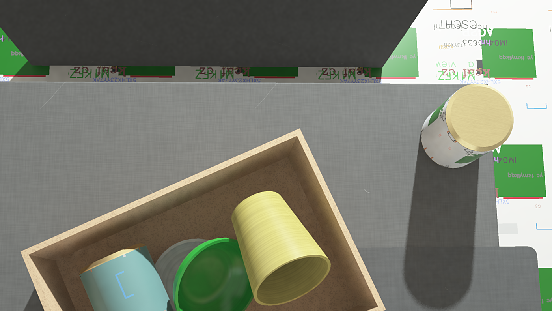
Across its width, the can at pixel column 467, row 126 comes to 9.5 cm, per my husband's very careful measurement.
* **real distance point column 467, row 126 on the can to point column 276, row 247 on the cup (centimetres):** 32.9
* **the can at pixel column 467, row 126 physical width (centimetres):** 9.5
